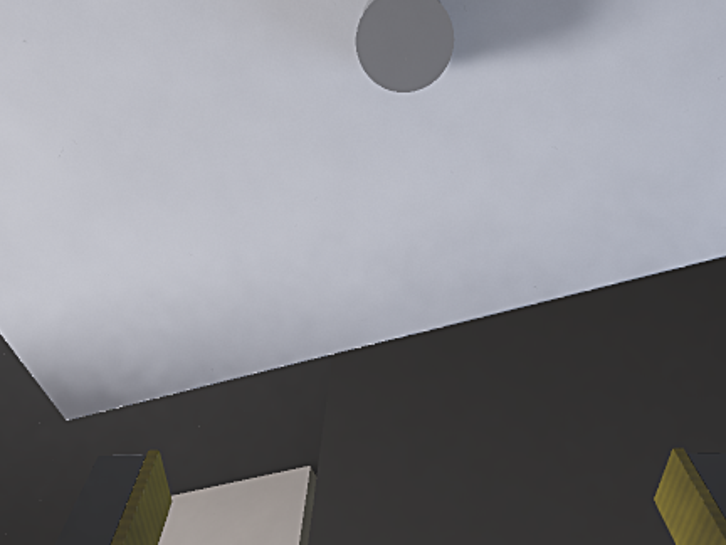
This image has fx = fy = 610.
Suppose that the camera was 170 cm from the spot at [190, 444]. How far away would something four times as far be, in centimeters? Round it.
680 cm

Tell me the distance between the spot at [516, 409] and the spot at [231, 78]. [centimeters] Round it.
Approximately 70 cm

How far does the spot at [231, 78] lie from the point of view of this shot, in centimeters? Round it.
Approximately 29 cm

